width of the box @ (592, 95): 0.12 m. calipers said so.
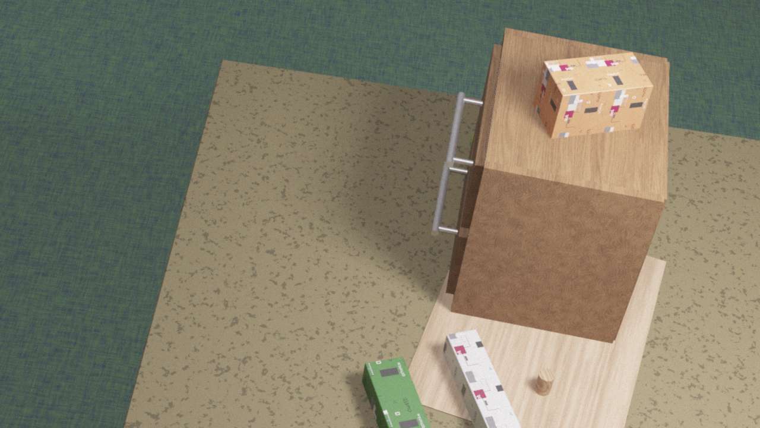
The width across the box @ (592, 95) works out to 0.12 m.
